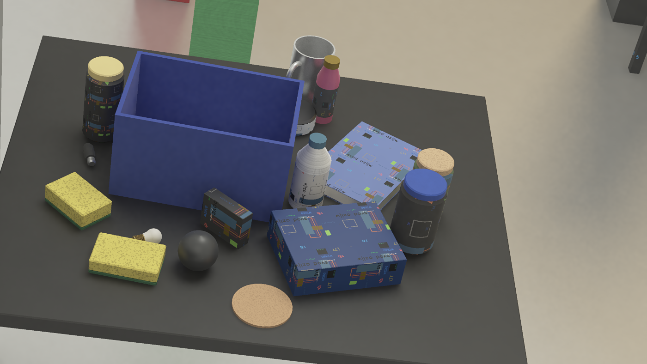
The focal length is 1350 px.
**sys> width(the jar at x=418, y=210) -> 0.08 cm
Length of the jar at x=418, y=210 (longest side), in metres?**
0.15 meters

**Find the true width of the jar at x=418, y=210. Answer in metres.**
It looks closer to 0.08 meters, so I'd double-check that 0.08 cm.

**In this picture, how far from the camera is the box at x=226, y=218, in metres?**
2.26 meters

